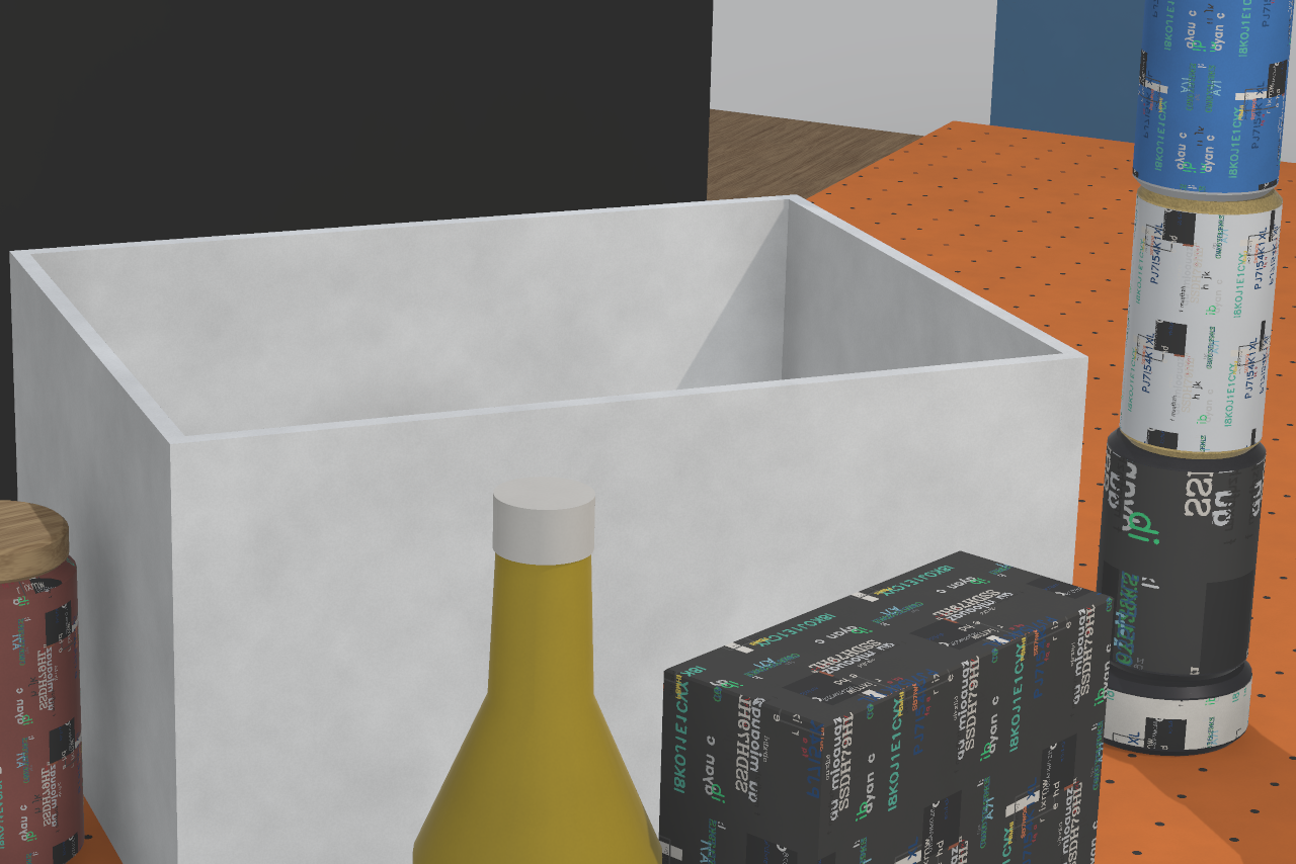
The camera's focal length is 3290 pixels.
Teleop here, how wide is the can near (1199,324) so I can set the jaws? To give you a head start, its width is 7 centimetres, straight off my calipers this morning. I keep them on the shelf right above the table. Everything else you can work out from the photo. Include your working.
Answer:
Real size = 7.0 cm (your figure)
Answer: 7.0 cm
